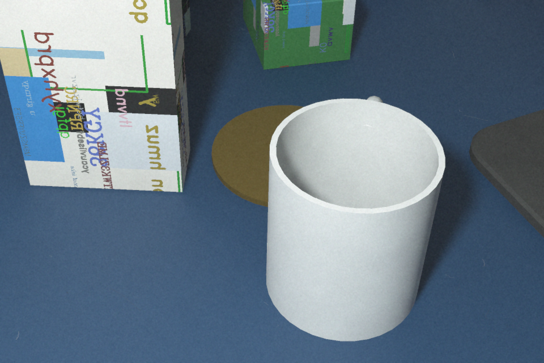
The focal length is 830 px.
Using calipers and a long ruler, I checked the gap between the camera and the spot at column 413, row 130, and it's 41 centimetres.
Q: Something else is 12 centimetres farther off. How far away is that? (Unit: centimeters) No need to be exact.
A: 53
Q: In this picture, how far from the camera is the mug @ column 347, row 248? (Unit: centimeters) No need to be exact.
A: 37
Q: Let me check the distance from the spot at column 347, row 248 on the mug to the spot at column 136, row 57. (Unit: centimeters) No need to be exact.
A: 15
